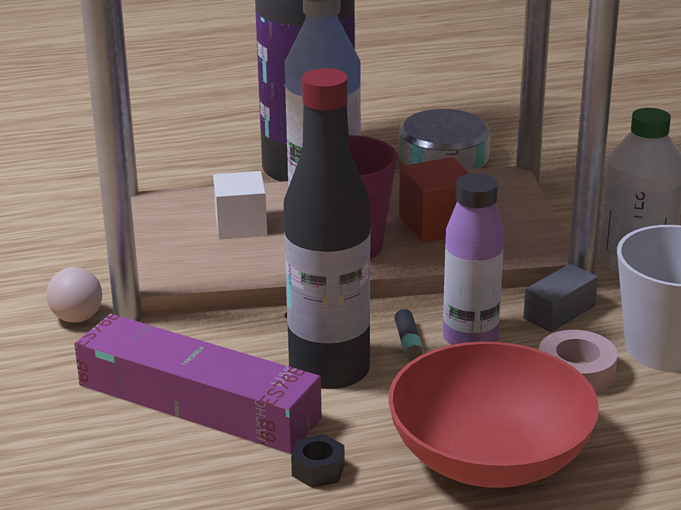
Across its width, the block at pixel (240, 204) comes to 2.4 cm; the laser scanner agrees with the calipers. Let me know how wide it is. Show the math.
True span = 2.4 cm (your figure)
So the width is 2.4 cm.
